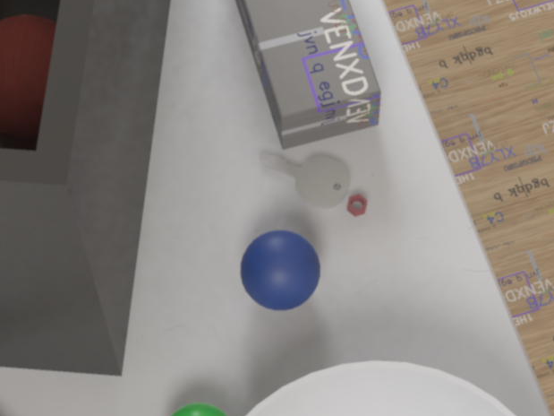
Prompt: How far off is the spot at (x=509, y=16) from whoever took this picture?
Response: 1840 mm.

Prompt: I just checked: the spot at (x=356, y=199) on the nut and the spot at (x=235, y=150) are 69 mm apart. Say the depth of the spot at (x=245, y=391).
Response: That's 869 mm.

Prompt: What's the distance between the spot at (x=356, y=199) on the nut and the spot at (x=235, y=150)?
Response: I get 69 mm.

